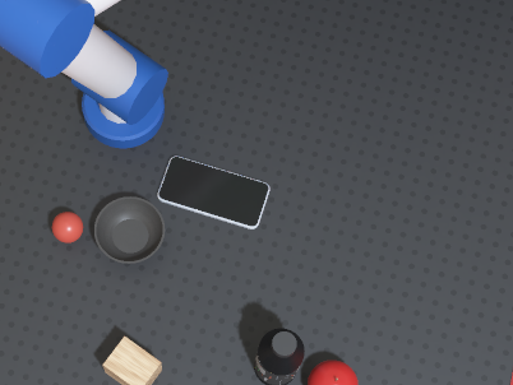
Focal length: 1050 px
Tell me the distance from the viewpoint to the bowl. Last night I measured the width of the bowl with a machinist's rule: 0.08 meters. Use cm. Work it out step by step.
Actual size = 8.0 cm (given)
Edge pixels: (95, 230), (163, 230)
Size in the image = 163 - 95 = 68 px
Distance from the camera = focal length · actual size / size in the image = 1050 · 8.0 / 68 = 123.5 cm
